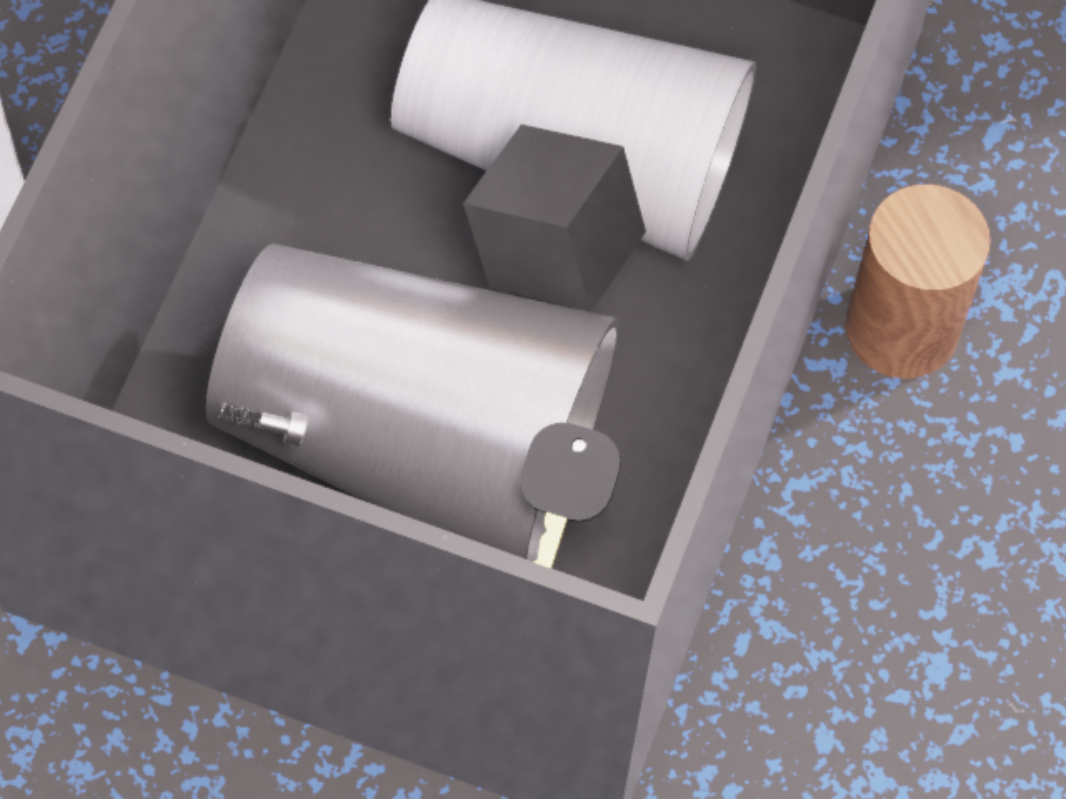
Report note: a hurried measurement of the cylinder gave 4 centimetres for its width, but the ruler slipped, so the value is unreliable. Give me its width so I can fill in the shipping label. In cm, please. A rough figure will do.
about 3 centimetres
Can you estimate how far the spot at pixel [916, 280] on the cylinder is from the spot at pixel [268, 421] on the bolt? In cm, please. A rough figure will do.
about 20 centimetres
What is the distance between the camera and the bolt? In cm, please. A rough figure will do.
about 97 centimetres
